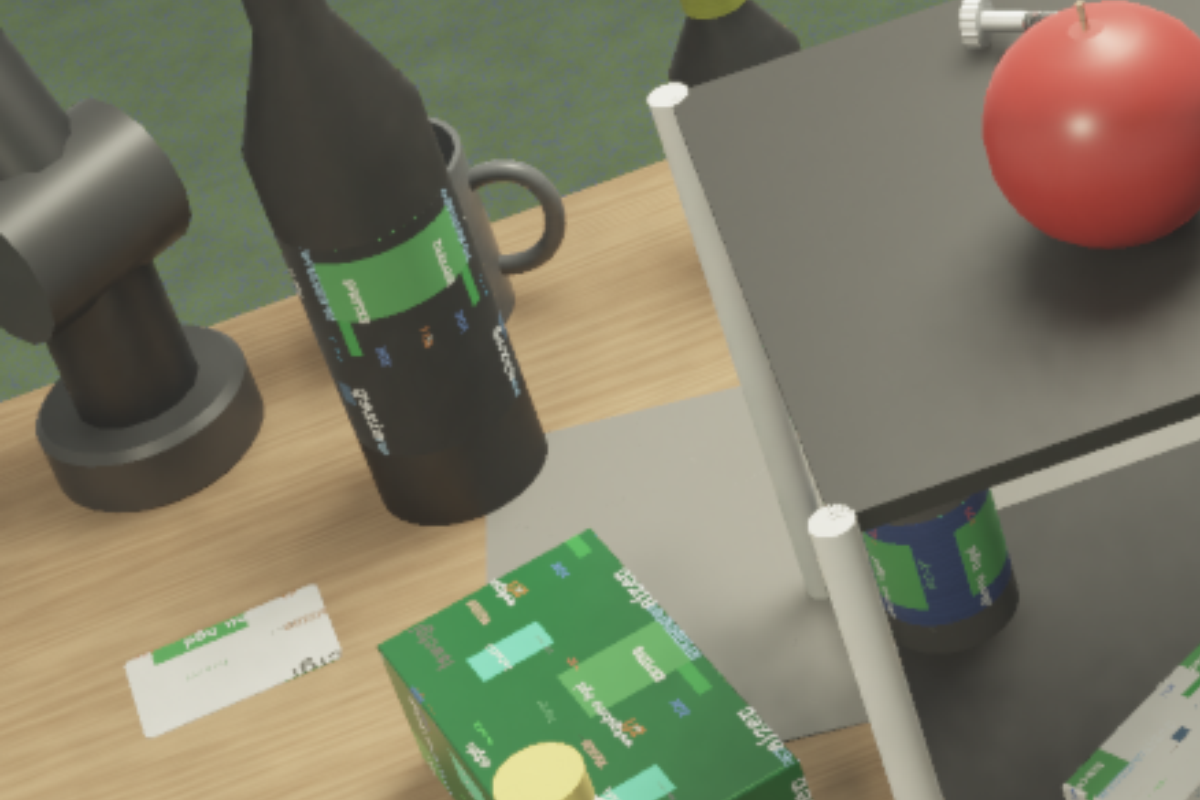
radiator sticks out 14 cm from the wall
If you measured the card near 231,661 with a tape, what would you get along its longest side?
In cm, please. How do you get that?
Distance ≈ 148.9 cm
Endpoints: (135, 702), (326, 621)
Apparent size = √((326 - 135)² + (702 - 621)²) = 207 px
Focal length ≈ 3570 px
Physical size = distance × apparent size / focal length = 148.9 × 207 / 3570 = 8.6 cm
